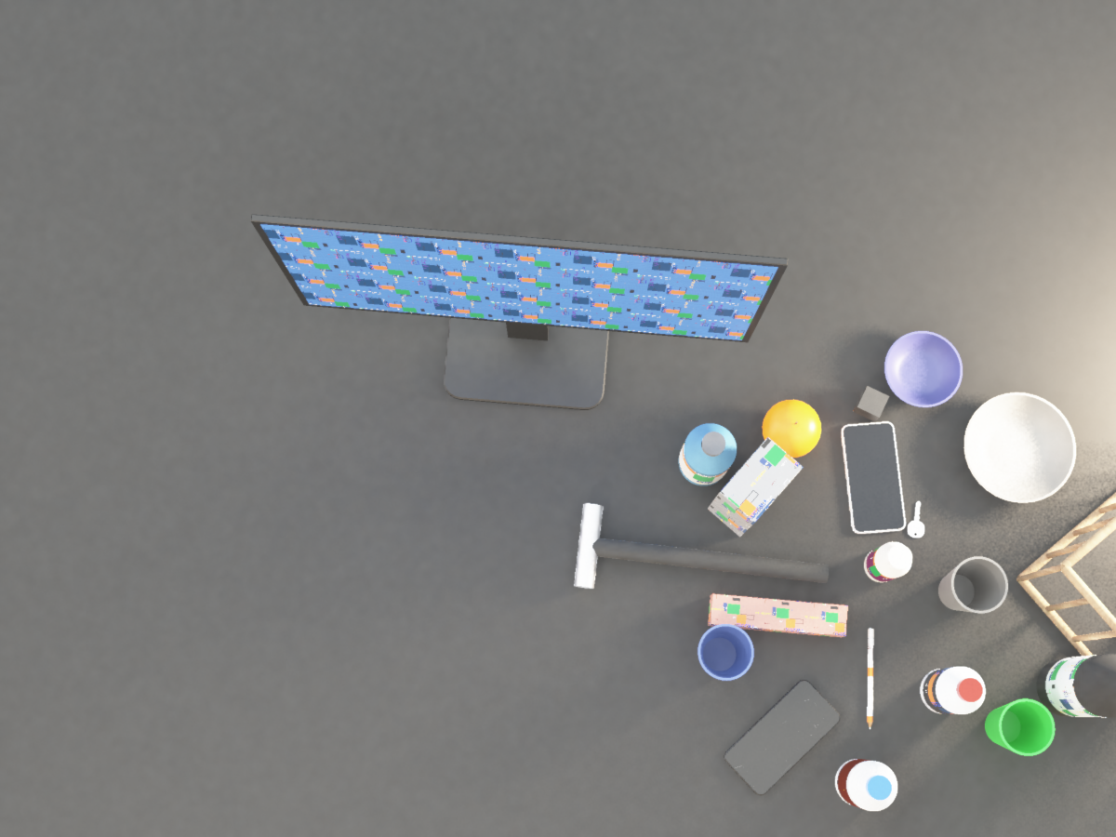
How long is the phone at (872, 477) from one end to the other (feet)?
Maybe 0.5 ft.
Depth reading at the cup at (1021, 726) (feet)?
It's about 6.7 ft away.
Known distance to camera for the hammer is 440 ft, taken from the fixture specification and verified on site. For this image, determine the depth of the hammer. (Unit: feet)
It looks closer to 6.8 ft, so I'd double-check that 440 ft.
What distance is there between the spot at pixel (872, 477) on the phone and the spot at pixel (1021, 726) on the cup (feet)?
roughly 1.2 ft
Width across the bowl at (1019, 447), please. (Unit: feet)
It's about 0.5 ft across.
